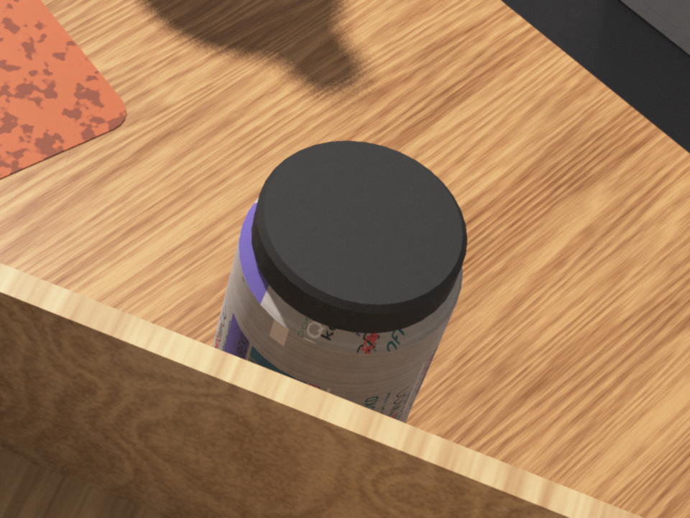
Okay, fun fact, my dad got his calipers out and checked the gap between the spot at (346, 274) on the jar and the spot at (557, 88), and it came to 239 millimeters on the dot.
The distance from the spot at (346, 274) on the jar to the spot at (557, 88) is 239 millimeters.
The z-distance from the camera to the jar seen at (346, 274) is 454 millimeters.
